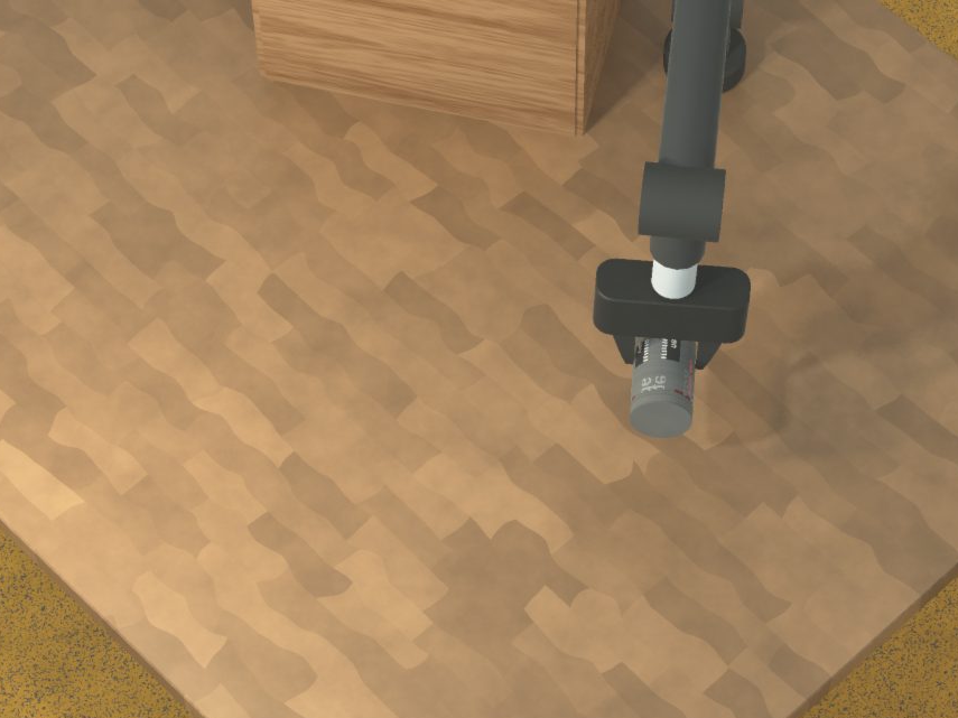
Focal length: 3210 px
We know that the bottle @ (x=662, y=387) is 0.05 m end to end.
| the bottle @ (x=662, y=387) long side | 0.05 m |
